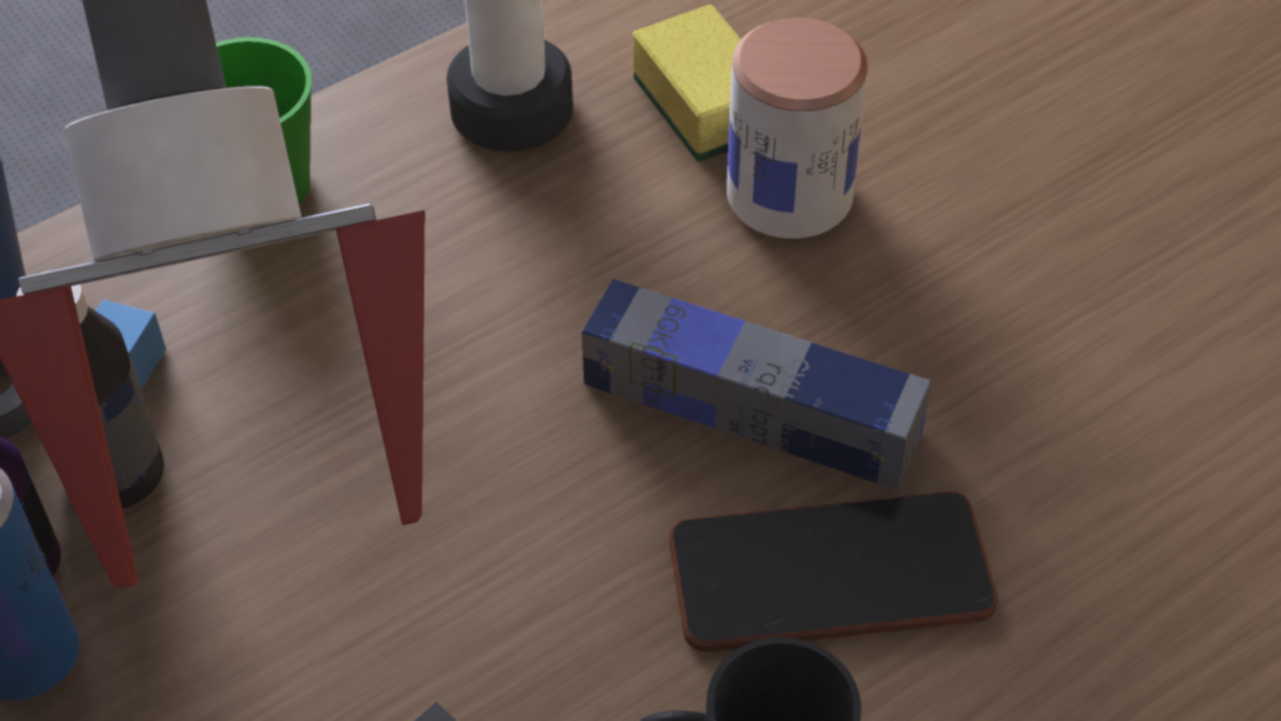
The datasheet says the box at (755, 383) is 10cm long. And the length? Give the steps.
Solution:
Physical size ≈ 10.0 cm (as stated)
So the length is 10.0 cm.
